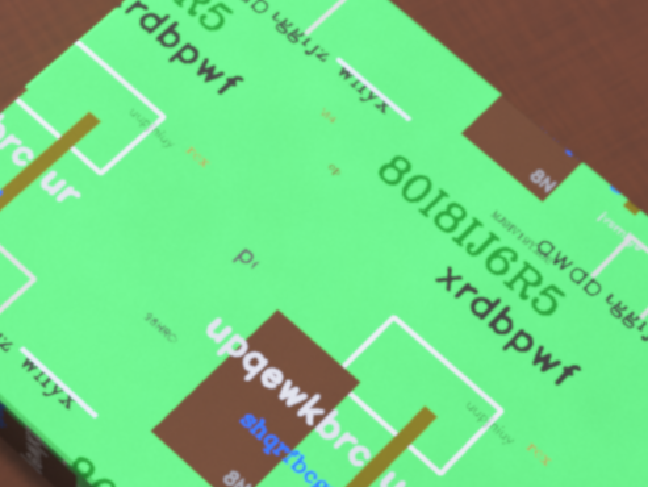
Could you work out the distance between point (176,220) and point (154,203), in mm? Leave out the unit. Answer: 6
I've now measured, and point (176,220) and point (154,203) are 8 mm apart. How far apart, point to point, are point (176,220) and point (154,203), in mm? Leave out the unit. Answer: 8
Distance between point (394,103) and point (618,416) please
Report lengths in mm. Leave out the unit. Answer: 111
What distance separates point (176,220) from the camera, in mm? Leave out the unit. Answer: 725
